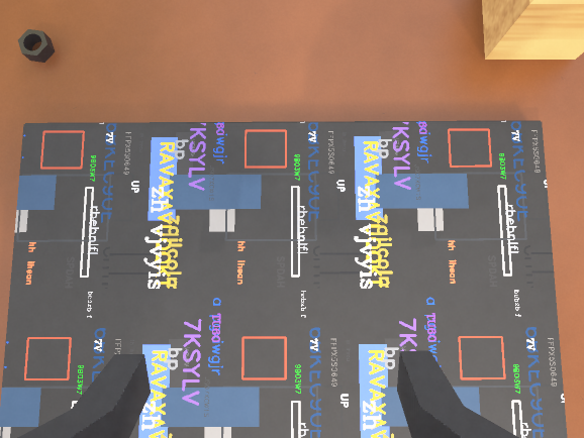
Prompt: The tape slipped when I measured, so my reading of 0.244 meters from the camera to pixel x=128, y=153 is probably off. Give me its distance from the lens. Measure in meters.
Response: about 0.2 meters

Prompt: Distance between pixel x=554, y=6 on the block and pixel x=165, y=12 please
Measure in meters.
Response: about 0.176 meters

